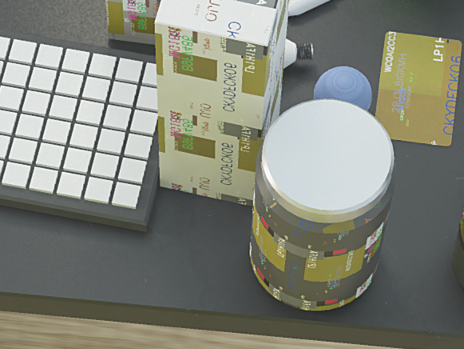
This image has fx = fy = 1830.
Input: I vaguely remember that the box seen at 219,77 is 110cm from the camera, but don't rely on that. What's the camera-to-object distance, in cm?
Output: Depth: 109.8 cm.
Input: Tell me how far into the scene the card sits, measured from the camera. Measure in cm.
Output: 127.5 cm.
